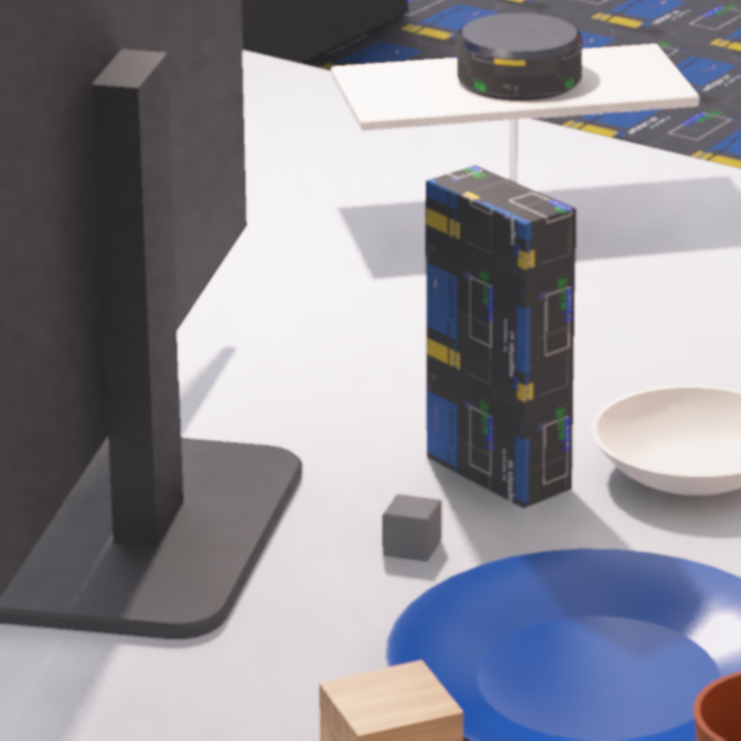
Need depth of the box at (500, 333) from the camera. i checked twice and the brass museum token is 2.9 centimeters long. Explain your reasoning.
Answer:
Actual span ≈ 18.6 cm
Endpoints: (500, 176), (500, 496)
Span in the image = 496 - 176 = 320 px
Focal length ≈ 3350 px
Depth = focal length × actual span / span in the image = 3350 × 18.6 / 320 = 194.7 cm
